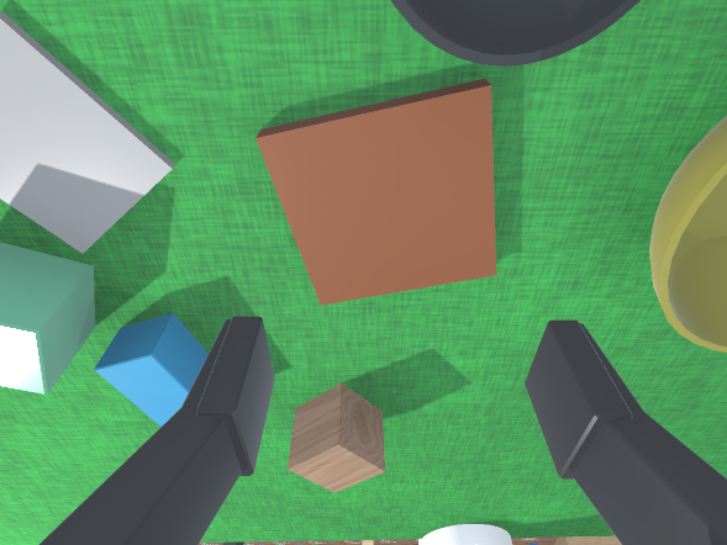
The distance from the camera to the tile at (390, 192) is 161 mm.
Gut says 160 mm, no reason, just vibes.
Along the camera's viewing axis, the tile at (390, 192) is 161 mm out.
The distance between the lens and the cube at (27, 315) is 163 mm.
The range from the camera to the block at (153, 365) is 194 mm.
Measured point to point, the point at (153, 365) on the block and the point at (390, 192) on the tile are 137 mm apart.
